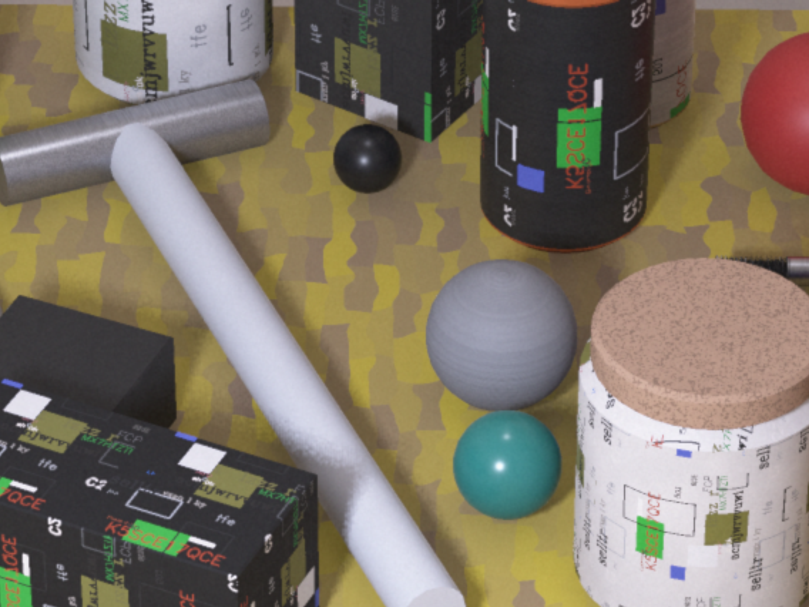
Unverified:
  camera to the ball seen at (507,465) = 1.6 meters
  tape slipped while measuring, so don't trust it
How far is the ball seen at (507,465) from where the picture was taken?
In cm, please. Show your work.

Real size ≈ 3.9 cm
Endpoints: (453, 465), (561, 465)
Apparent size = 561 - 453 = 108 px
Focal length ≈ 4700 px
Distance from the camera = focal length * real size / apparent size = 4700 * 3.9 / 108 = 169.7 cm
